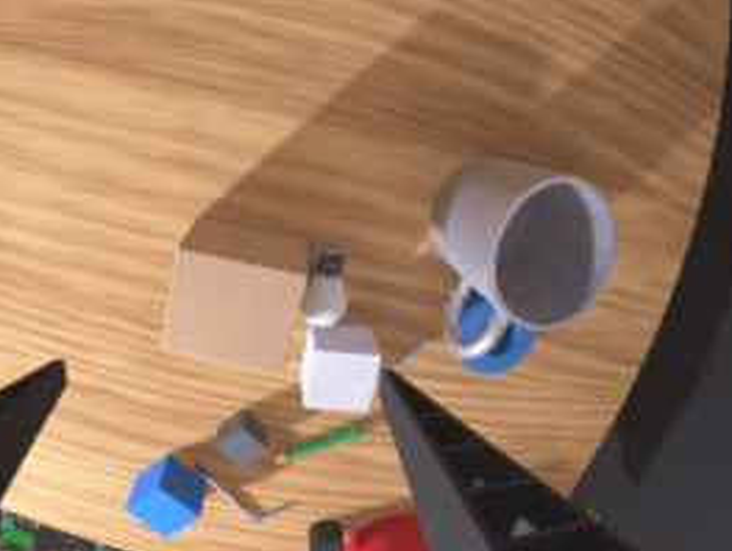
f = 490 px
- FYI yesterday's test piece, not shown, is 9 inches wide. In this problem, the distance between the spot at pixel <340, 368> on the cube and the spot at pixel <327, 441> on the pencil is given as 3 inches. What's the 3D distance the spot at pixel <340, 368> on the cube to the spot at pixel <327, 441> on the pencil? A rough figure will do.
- You said it's 3 inches.
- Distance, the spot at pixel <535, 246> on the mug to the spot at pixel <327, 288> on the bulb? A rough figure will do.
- I get 5 inches.
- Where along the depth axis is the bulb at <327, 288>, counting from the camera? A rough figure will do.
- That's 10 inches.
